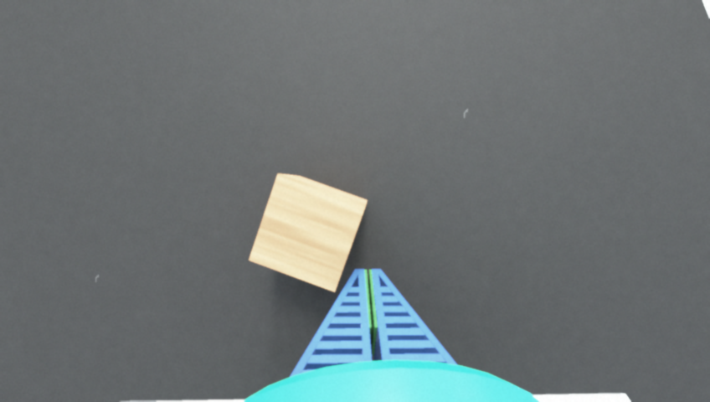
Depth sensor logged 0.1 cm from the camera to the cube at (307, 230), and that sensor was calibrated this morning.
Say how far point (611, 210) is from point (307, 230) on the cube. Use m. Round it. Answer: Approximately 0.12 meters
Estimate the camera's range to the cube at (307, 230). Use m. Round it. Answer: About 0.1 meters, going by the photo. Is 0.1 cm a typo?
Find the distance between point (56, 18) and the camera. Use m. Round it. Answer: Approximately 0.13 meters
